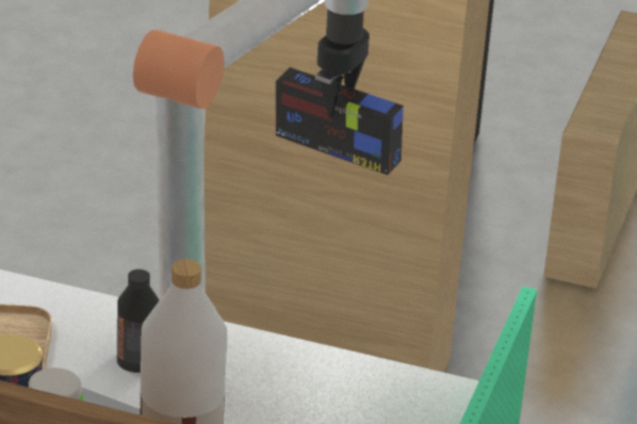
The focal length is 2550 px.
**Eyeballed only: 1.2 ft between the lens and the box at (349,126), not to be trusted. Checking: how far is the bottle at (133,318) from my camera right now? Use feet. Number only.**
11.1

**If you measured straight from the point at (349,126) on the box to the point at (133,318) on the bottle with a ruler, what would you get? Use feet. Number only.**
1.3

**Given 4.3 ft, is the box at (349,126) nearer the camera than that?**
nope

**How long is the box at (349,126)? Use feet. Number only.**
0.6

